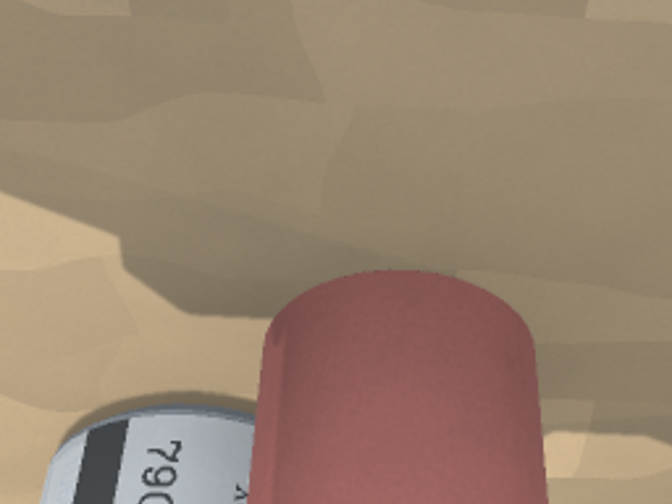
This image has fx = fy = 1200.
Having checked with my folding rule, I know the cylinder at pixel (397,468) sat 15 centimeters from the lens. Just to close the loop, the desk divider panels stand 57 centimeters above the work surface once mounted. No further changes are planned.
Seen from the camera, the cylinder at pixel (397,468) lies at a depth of 15 centimeters.
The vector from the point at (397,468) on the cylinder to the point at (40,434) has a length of 8.4 centimeters.
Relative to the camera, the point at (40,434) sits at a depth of 20.9 centimeters.
